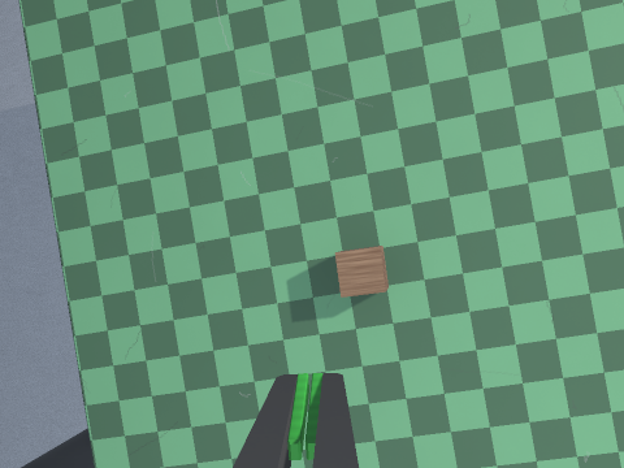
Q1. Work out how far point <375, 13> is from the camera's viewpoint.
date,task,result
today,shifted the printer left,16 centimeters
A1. approx. 26.8 centimeters

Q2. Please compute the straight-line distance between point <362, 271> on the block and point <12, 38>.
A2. approx. 107.8 centimeters

